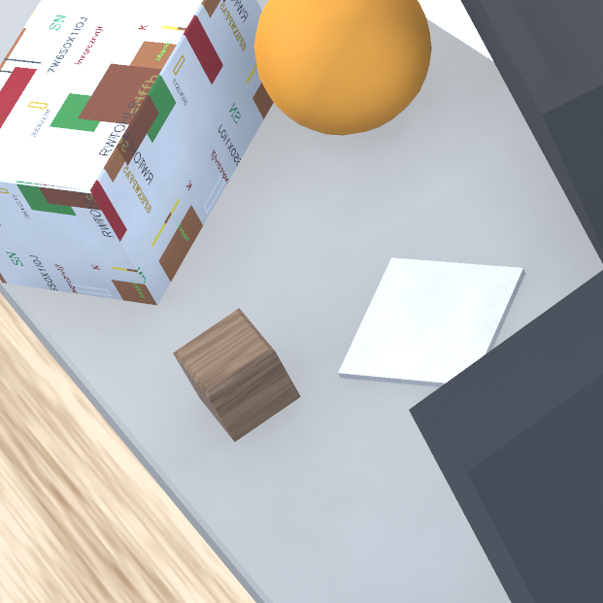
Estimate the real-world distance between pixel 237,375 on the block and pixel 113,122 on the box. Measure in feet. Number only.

0.4

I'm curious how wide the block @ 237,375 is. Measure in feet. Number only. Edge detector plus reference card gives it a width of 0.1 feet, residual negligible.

0.1

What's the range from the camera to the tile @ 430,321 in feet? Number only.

4.5

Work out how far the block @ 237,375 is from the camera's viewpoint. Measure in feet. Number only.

4.4

